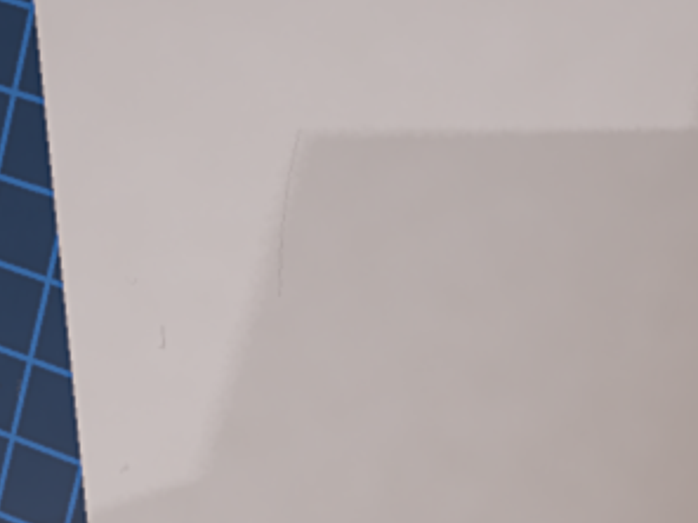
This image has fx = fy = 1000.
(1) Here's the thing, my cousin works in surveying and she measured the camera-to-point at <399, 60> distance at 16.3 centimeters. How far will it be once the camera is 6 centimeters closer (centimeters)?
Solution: Going by the figure you gave, it's 10.3 centimeters.
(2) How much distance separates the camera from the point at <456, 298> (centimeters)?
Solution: 15.8 centimeters.
